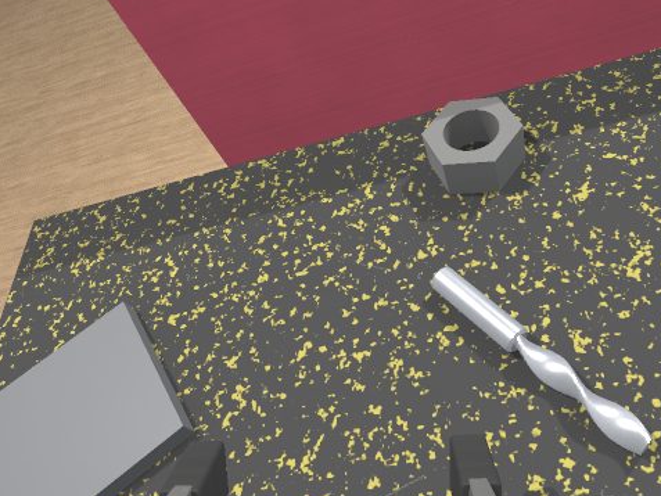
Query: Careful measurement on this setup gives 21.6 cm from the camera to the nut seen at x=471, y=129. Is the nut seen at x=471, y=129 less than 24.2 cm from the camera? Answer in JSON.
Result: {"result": true}
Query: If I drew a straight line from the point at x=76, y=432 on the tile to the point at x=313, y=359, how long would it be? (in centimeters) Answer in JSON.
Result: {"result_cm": 8.4}
